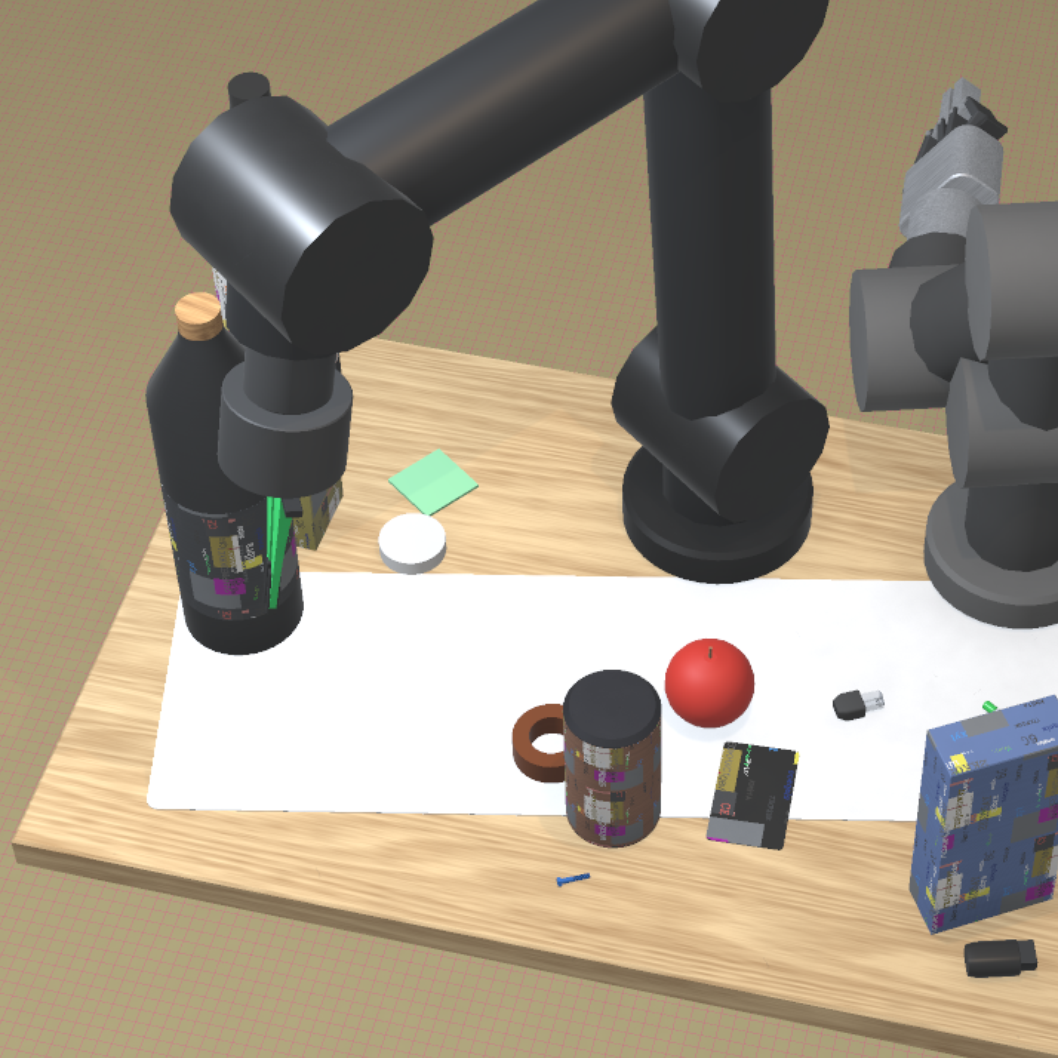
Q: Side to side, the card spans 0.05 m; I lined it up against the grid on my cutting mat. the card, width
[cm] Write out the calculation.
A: True size = 5.0 cm (from the question)
Answer: 5.0 cm
